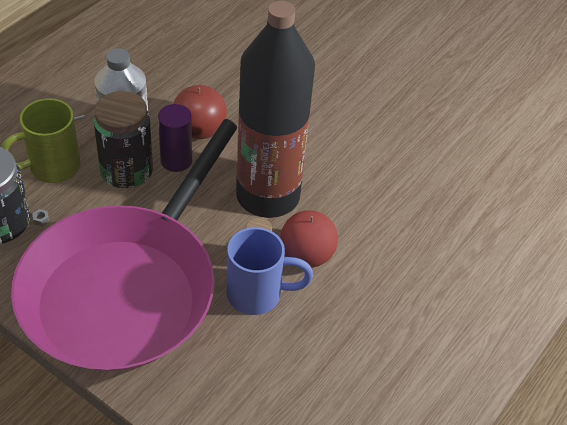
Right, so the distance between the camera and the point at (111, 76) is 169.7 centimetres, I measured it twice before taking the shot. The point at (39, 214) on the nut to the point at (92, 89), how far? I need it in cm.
Roughly 34.3 centimetres.
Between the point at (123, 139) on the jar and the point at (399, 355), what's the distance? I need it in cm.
Roughly 59.6 centimetres.
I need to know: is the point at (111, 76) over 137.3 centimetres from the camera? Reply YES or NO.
YES.
